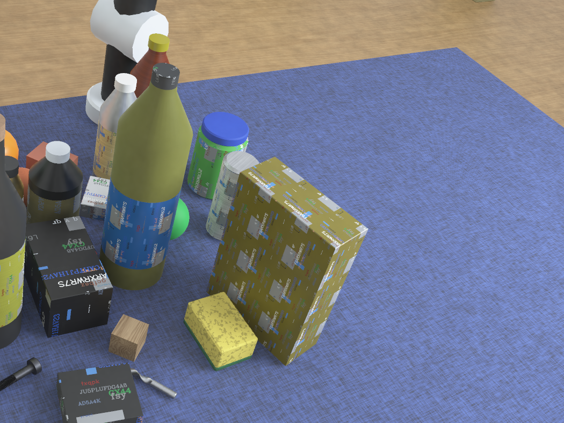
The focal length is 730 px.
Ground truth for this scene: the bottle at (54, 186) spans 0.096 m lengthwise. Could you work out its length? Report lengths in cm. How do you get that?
Real size = 9.6 cm (your figure)
There's nothing to calculate: the length is 9.6 cm.
